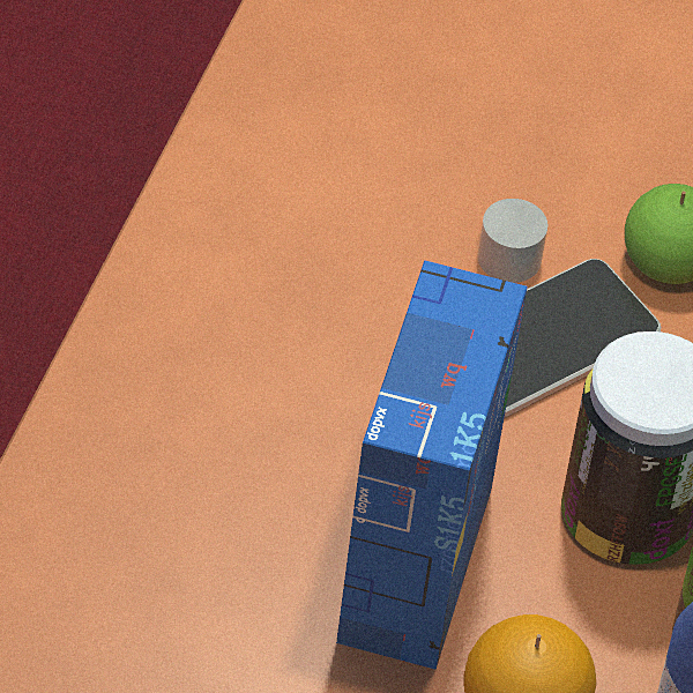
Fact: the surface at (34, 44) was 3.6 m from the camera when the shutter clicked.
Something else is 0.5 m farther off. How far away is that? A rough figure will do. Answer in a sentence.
That comes to 4.1 m.
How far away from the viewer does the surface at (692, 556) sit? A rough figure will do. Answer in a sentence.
That's 2.2 m.
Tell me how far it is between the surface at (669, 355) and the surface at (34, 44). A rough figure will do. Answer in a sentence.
I get 1.5 m.
